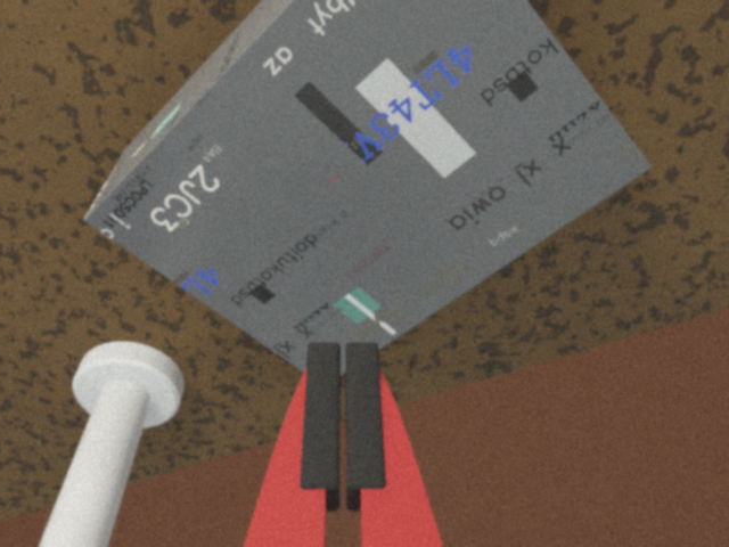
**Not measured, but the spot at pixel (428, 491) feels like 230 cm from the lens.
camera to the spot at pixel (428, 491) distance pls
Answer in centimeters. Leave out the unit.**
197.5

